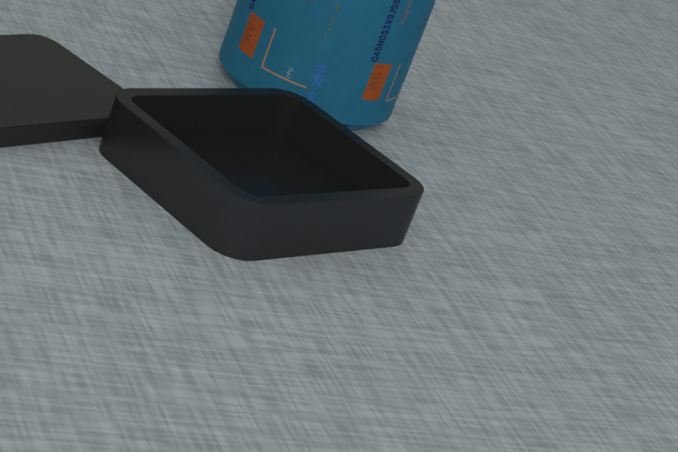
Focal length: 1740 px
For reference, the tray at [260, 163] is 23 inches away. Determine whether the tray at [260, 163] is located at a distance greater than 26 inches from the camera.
No.
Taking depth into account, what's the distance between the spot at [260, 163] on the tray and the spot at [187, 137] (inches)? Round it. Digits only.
1
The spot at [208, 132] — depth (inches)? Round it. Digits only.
23
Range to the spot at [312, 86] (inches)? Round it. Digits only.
25
